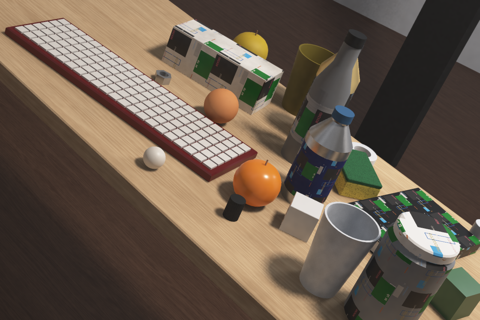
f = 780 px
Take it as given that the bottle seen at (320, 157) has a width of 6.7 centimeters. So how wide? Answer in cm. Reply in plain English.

6.7 centimeters wide.

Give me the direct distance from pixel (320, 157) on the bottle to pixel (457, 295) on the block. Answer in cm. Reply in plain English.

It comes to 26.3 centimeters.

